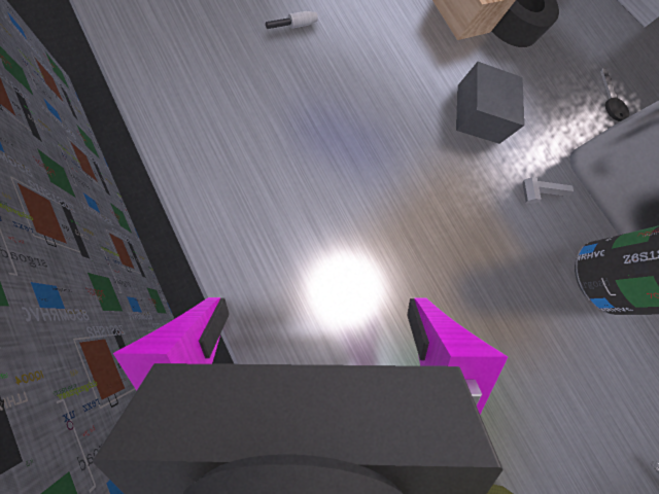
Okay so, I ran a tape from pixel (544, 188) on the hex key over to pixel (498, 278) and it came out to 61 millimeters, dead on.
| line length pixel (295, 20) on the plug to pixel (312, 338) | 161 millimeters |
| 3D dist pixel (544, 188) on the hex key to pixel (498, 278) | 61 millimeters |
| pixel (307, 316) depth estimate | 118 millimeters |
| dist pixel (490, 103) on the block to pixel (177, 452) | 187 millimeters |
